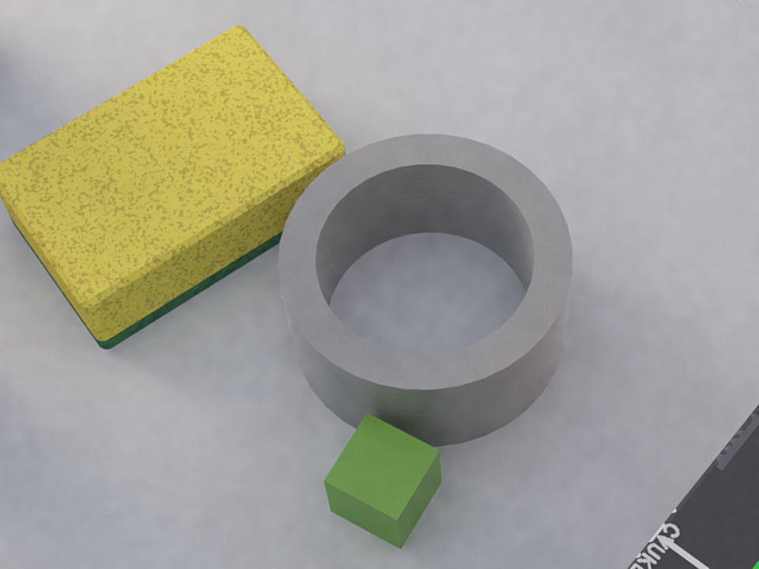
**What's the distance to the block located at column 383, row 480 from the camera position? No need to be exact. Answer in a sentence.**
Its depth is about 0.54 m.

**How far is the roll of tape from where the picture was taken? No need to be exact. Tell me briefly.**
Somewhere near 0.6 m.

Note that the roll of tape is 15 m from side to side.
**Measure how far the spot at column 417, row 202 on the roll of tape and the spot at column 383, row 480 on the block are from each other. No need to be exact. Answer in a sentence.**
That's roughly 0.11 m.

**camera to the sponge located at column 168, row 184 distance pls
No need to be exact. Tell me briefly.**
About 0.6 m from the camera.

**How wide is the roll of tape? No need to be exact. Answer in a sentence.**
15 m can't be right. It looks like about 0.1 m.

